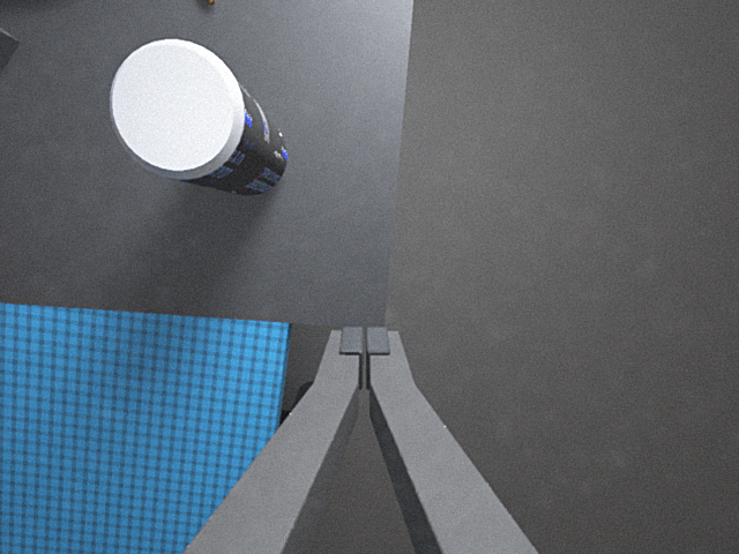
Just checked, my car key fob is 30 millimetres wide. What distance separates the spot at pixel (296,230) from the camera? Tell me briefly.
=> Approximately 308 millimetres.
